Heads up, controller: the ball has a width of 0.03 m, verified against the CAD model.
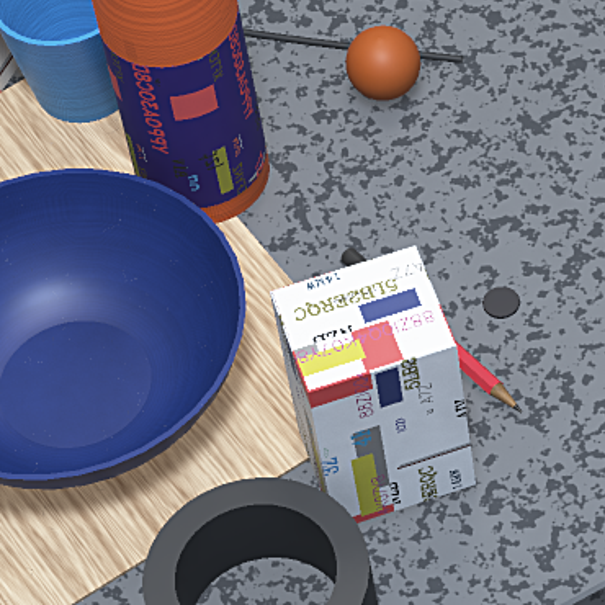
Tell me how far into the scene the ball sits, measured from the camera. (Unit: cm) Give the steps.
Real size = 3.0 cm (your figure)
Endpoints: (345, 63), (419, 63)
Apparent size = 419 − 345 = 74 px
Focal length ≈ 3410 px
Distance from the camera = focal length × real size / apparent size = 3410 × 3.0 / 74 = 138.2 cm
